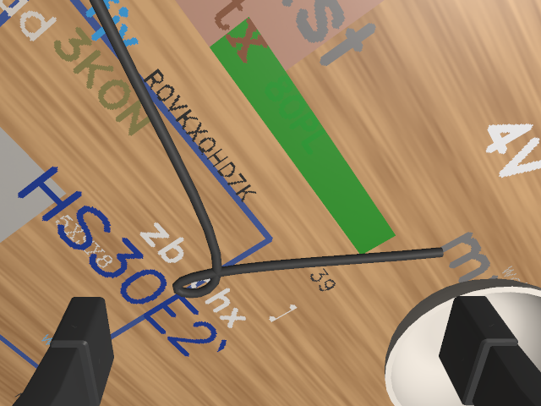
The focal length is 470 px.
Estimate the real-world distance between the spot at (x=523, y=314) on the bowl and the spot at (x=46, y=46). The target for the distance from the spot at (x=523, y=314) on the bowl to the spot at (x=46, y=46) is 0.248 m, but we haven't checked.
Around 0.258 m.
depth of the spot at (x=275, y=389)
About 0.277 m.
